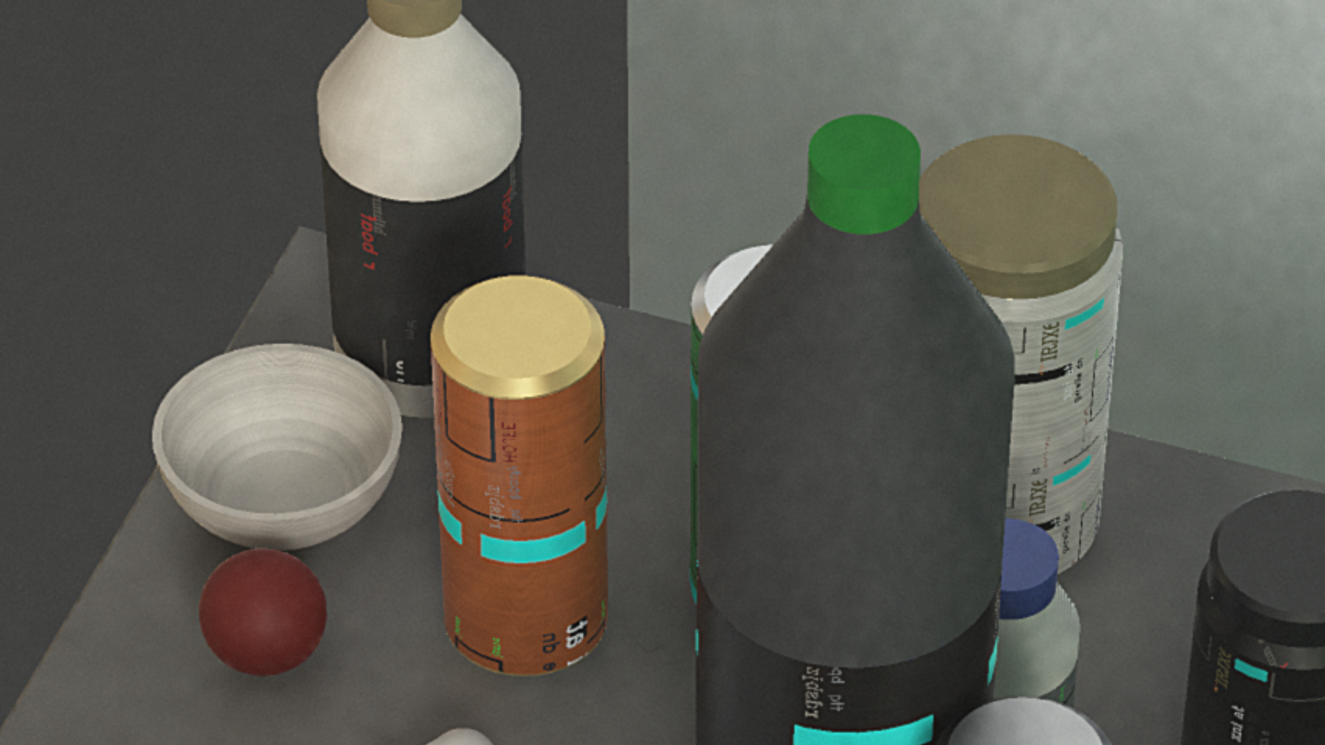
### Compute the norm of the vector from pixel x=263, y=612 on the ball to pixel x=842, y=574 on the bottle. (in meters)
0.27m

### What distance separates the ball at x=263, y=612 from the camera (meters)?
1.63m

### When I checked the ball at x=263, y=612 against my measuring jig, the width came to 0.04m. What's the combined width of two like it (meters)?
0.08m

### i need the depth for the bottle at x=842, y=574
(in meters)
1.45m

